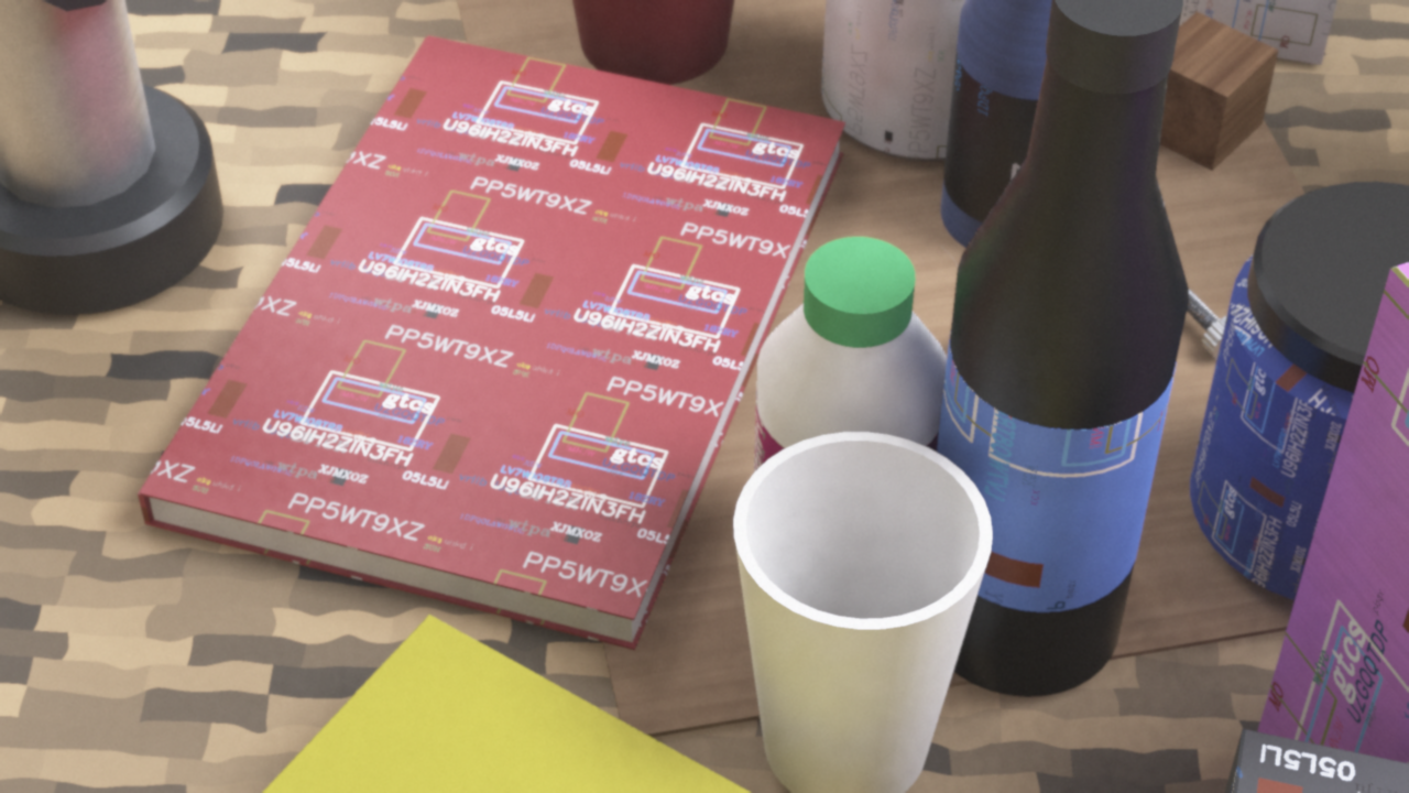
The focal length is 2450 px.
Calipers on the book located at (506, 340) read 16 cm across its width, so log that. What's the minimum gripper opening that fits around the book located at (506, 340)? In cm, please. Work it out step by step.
Real span ≈ 16.0 cm (as stated)
There's nothing to calculate: the width is 16.0 cm.
